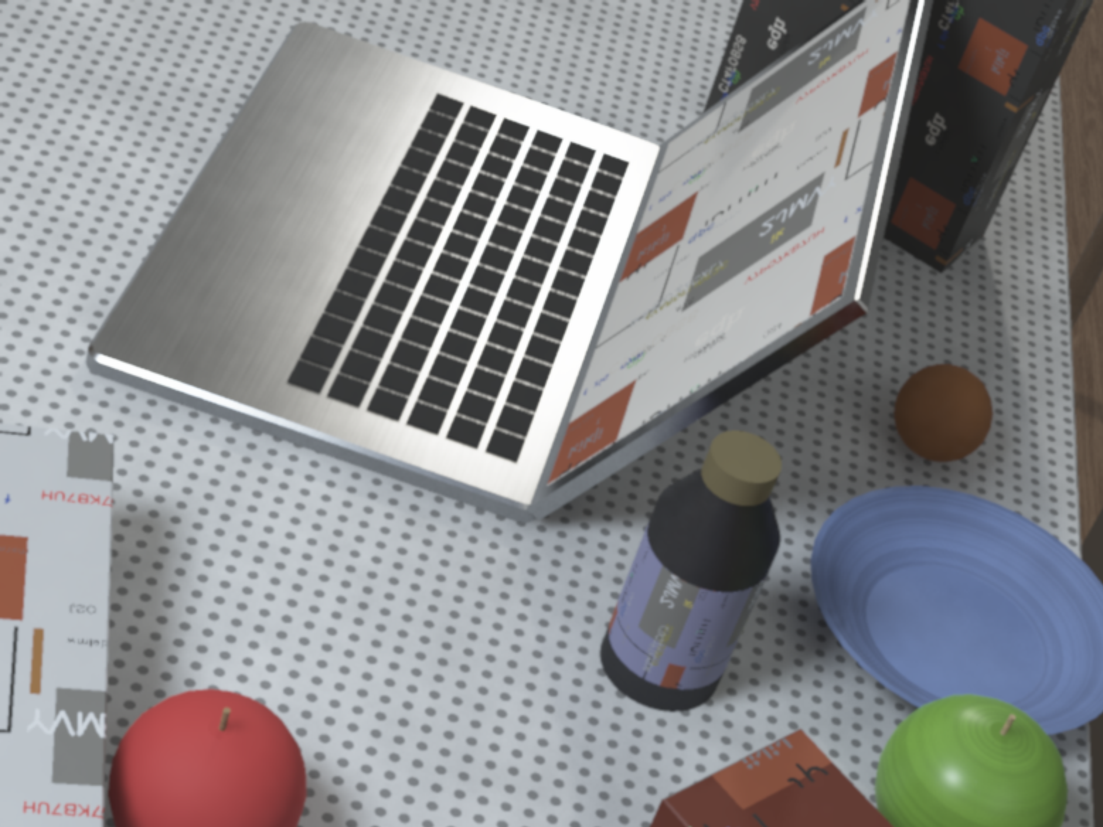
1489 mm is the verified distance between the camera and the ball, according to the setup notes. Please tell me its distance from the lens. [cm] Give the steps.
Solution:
Depth = 148.9 cm (as stated)
So the depth is 148.9 cm.
